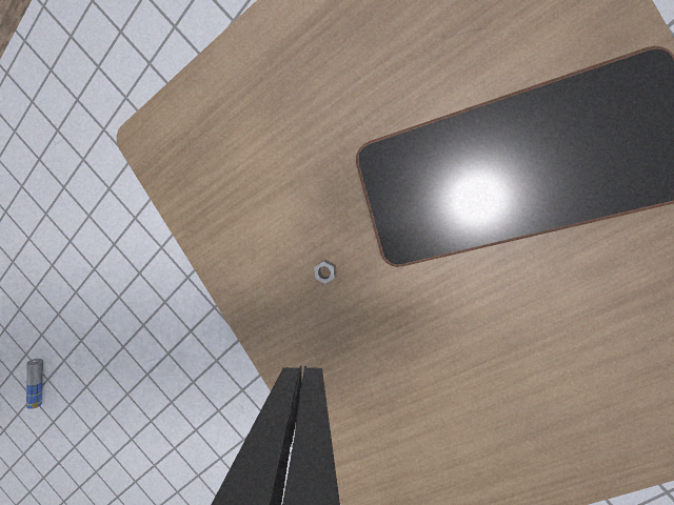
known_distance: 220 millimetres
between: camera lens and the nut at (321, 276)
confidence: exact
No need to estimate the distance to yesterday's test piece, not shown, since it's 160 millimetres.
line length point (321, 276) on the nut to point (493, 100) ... 141 millimetres
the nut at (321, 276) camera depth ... 220 millimetres
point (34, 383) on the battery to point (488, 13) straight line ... 434 millimetres
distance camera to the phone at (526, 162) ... 178 millimetres
